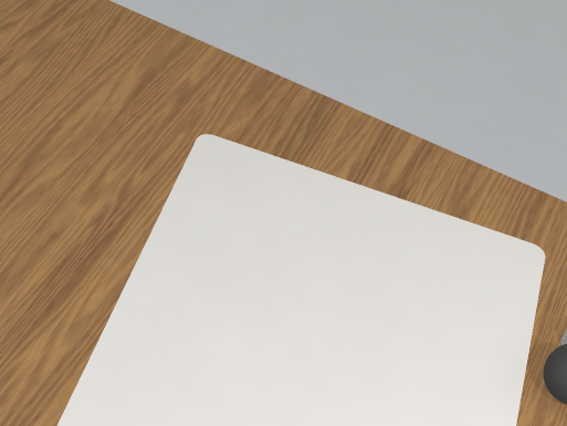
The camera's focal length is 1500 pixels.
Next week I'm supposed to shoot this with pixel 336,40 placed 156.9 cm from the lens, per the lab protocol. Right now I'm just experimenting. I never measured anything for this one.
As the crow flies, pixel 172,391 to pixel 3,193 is 19.4 cm.
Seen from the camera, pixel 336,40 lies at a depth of 258.9 cm.
